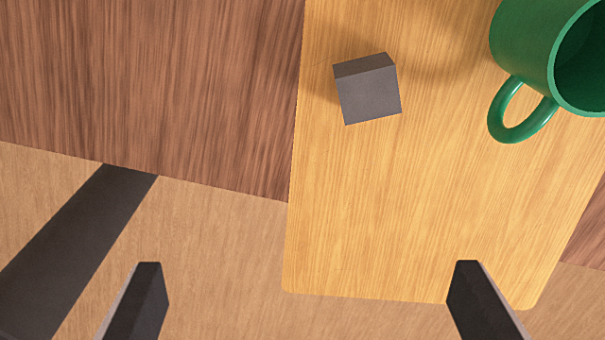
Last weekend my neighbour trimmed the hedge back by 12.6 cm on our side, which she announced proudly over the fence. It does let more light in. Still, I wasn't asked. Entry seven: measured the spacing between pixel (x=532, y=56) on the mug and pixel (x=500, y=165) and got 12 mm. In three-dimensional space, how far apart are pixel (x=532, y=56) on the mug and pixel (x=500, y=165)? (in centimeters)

That 12 mm doesn't fit this picture. I'd estimate 12 cm.

